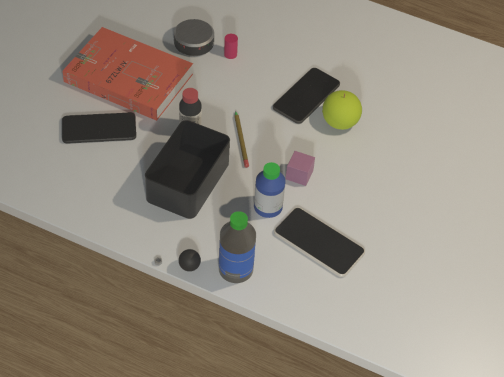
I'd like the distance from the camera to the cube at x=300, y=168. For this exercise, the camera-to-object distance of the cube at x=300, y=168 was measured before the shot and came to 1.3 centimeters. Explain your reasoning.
1.3 centimeters can't be right, so I'll go by the picture.
True size ≈ 4.9 cm
Edges: (287, 164), (312, 172)
Size in pixels = sqrt((312 - 287)^2 + (172 - 164)^2) = 26 px
Focal length ≈ 1080 px
Distance from the camera = focal length * true size / size in pixels = 1080 * 4.9 / 26 = 203.5 cm
